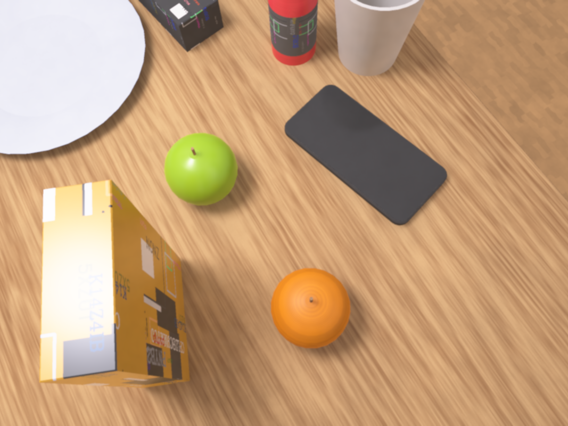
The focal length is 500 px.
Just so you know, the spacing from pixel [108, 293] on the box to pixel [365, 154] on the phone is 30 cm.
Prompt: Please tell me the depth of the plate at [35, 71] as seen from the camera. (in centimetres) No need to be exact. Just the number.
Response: 55

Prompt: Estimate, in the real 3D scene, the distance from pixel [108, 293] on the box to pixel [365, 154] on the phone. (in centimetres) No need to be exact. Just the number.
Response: 30

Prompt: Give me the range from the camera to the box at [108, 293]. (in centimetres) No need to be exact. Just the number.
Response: 27

